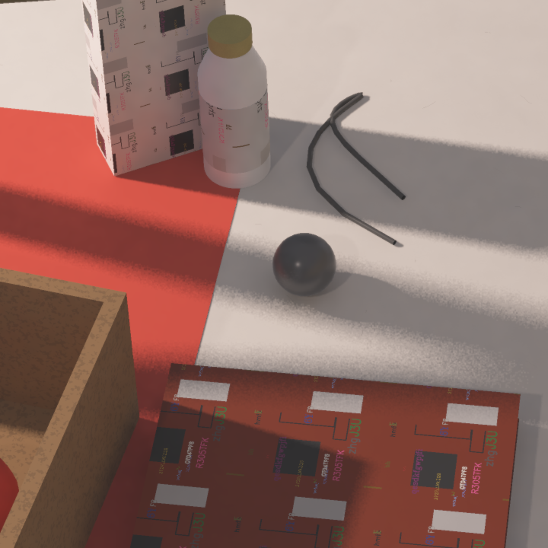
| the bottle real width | 0.05 meters |
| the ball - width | 0.04 meters |
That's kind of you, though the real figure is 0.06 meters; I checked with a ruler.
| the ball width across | 0.06 meters |
